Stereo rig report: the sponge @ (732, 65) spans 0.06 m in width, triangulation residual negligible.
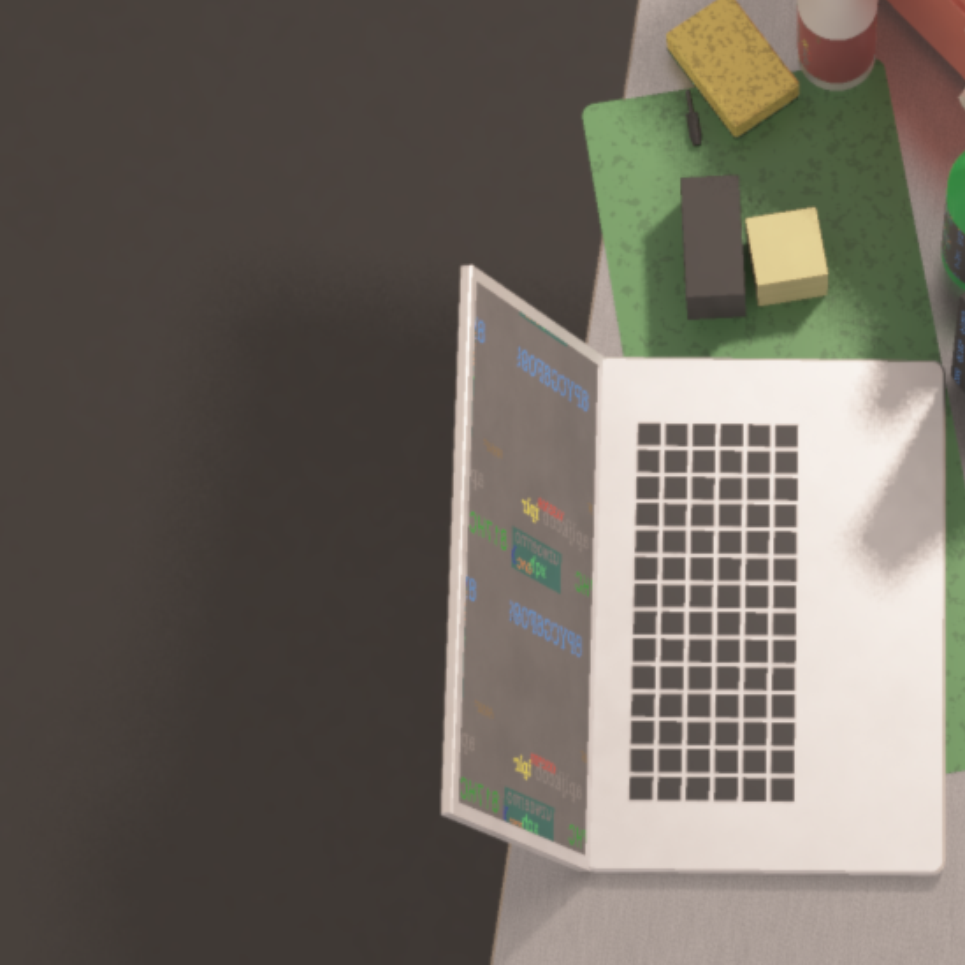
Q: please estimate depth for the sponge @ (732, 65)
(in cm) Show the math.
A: Physical size: about 6.0 cm (as stated)
Edge pixels: (698, 91), (765, 41)
Apparent size = sqrt((765 - 698)^2 + (91 - 41)^2) = 84 px
Focal length: about 4270 px
Distance = focal length * physical size / apparent size = 4270 * 6.0 / 84 = 305.0 cm
